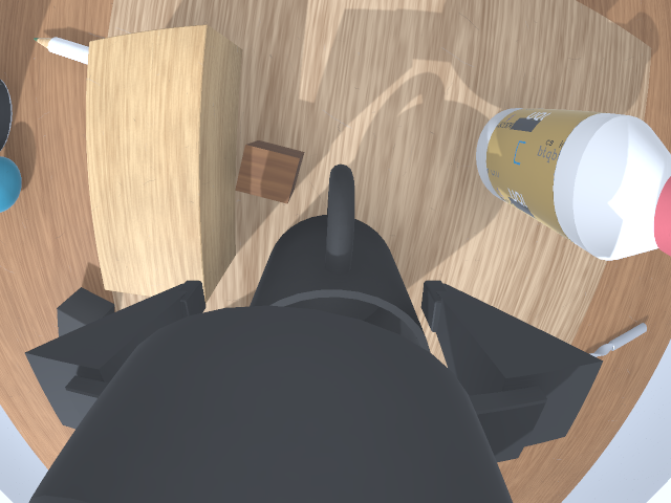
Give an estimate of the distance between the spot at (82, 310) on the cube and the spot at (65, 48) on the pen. around 18.4 cm
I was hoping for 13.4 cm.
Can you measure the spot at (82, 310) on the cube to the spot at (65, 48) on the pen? around 18.4 cm
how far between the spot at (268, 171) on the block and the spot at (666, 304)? around 40.3 cm
